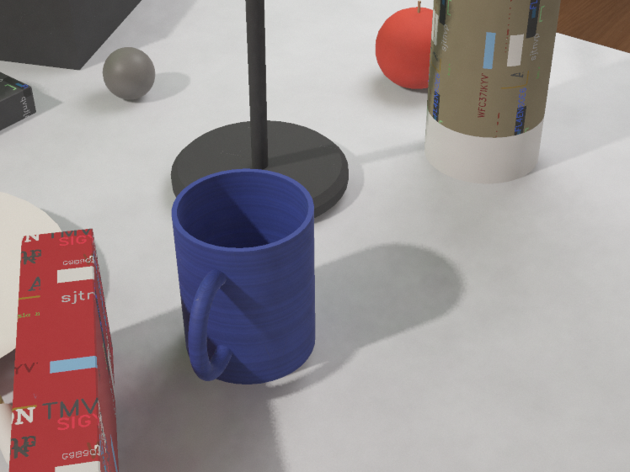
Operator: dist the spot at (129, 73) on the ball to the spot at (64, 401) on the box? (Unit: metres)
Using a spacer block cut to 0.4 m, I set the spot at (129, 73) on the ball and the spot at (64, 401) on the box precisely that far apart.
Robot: 0.4 m.
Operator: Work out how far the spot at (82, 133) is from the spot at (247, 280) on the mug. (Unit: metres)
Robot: 0.305 m.
